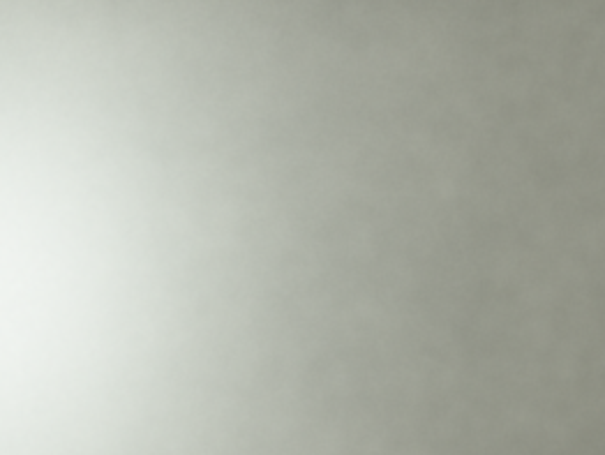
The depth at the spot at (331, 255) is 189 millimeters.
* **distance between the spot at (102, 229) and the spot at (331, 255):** 42 millimeters
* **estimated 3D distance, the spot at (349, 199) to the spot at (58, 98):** 55 millimeters
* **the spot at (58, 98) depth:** 171 millimeters
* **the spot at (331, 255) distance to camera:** 189 millimeters
